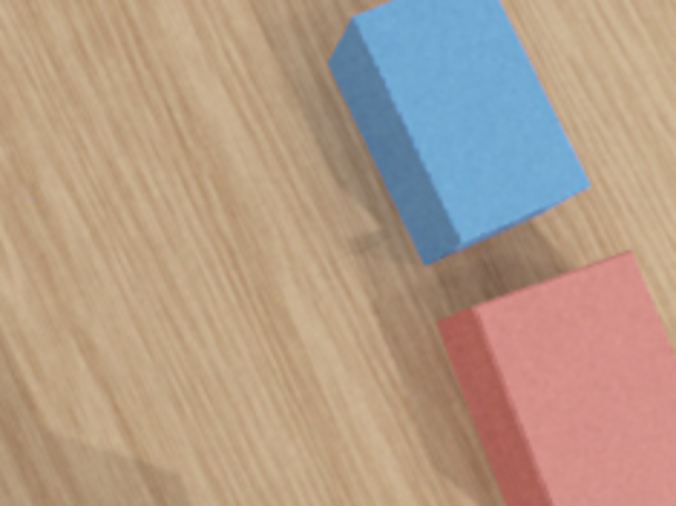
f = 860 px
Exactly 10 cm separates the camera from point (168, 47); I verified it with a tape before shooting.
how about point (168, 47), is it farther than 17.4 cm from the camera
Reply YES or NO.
NO

